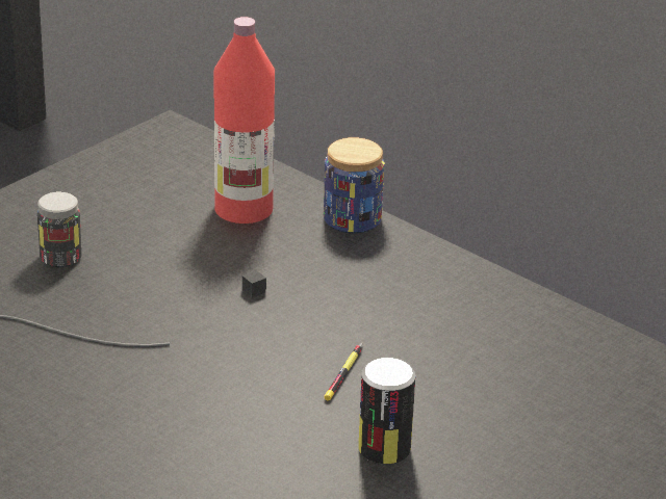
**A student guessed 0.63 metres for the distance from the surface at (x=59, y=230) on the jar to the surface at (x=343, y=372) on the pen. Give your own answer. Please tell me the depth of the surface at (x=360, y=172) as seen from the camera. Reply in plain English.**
The surface at (x=360, y=172) sits 2.77 metres from the camera.

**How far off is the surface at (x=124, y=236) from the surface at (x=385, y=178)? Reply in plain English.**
The 3D distance between the surface at (x=385, y=178) and the surface at (x=124, y=236) comes to 2 metres.

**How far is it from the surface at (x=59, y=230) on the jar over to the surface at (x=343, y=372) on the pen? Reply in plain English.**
The Euclidean distance from the surface at (x=59, y=230) on the jar to the surface at (x=343, y=372) on the pen measures 0.47 metres.

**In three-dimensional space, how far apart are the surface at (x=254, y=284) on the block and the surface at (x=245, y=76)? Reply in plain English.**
The segment joining the surface at (x=254, y=284) on the block and the surface at (x=245, y=76) has a length of 0.3 metres.

